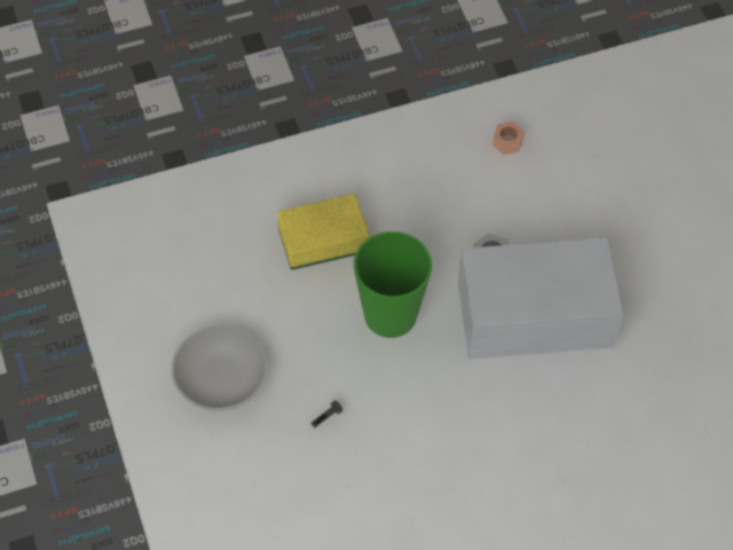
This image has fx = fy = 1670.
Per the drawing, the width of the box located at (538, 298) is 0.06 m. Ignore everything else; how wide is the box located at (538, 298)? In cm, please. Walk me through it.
True size ≈ 6.0 cm (from the question)
There's nothing to calculate: the width is 6.0 cm.
